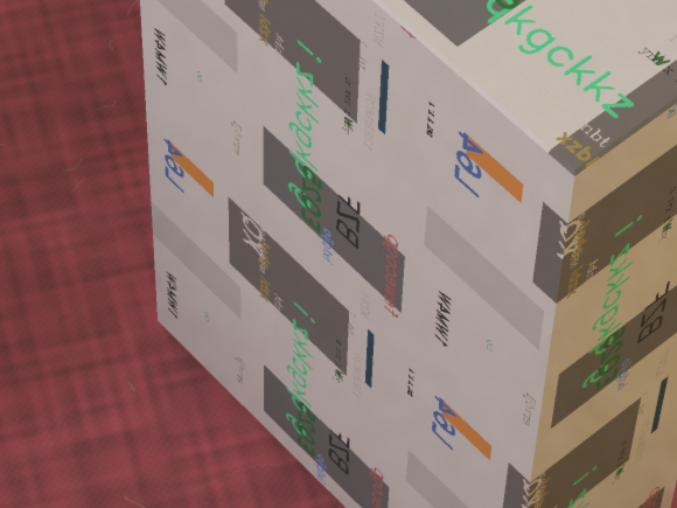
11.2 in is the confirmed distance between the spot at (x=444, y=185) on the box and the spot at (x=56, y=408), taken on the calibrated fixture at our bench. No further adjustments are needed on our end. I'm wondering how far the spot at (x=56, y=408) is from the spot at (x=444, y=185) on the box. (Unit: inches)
11.2 in
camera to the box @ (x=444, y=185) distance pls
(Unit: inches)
approx. 33.8 in
